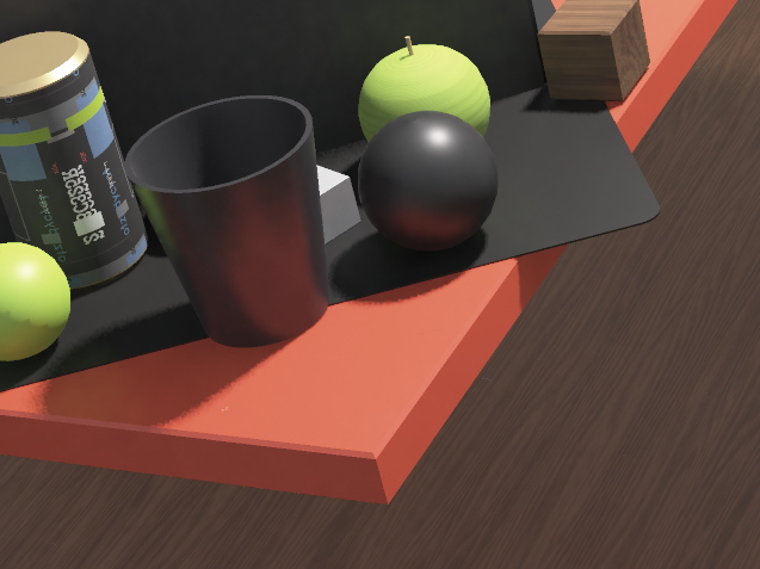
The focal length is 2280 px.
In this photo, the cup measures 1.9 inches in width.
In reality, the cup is 1.9 inches wide.
